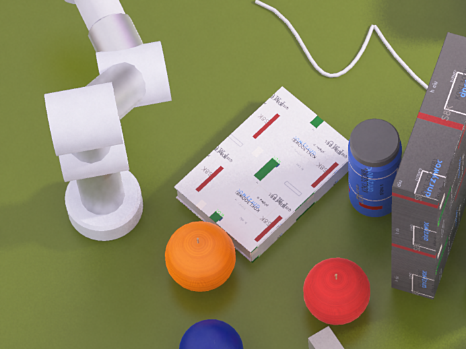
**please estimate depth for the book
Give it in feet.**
approximately 9.7 feet

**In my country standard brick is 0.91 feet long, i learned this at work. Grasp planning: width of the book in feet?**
approximately 0.6 feet

